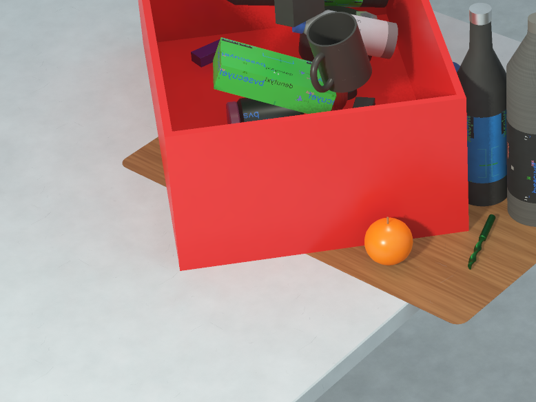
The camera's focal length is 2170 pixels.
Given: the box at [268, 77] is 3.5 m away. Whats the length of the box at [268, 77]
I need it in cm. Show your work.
Distance: about 350.0 cm (given)
Edges: (213, 61), (335, 95)
Apparent size = sqrt((335 - 213)^2 + (95 - 61)^2) = 127 px
Actual size = distance * apparent size / focal length = 350.0 * 127 / 2170 = 20.5 cm
